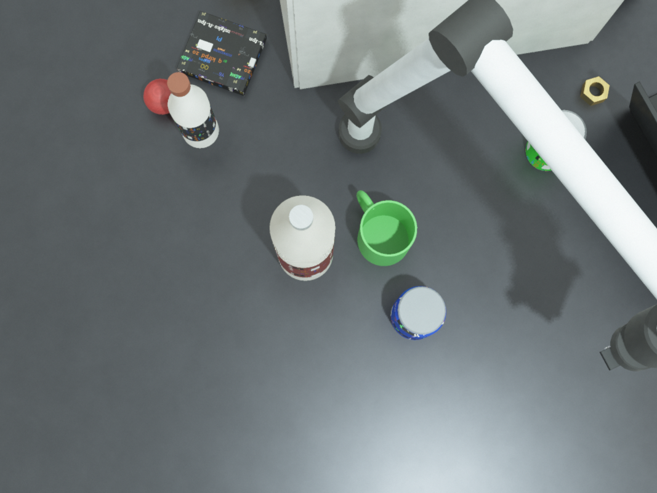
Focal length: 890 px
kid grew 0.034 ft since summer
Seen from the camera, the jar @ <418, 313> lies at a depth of 4.3 ft.
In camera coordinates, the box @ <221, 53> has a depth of 4.8 ft.
